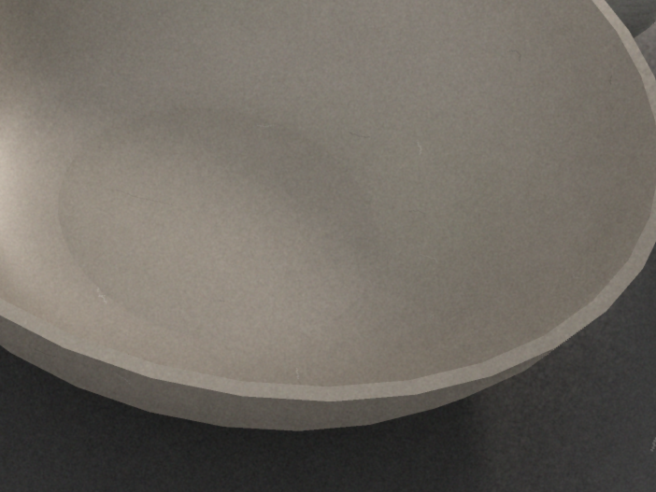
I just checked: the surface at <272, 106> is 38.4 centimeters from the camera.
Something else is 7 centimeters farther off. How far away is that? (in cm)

45.4

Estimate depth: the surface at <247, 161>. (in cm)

37.1

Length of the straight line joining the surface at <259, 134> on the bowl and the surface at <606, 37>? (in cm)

7.8

